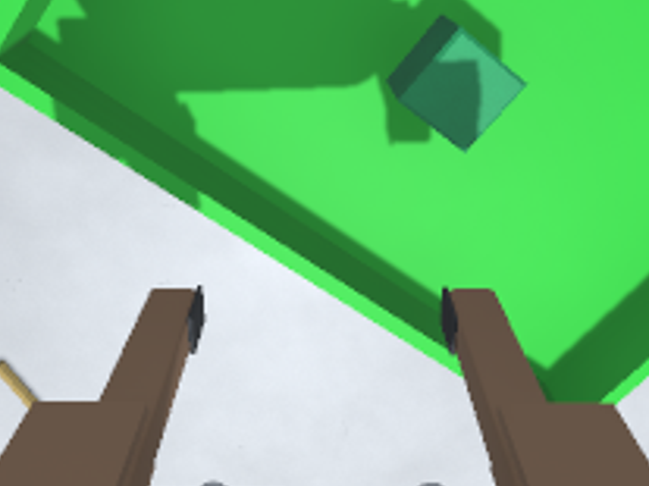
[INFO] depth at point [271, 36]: 8.3 inches.
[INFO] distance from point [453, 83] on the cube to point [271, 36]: 2.5 inches.
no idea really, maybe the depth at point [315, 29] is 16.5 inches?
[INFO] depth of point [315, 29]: 8.3 inches.
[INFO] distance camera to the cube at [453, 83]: 7.6 inches.
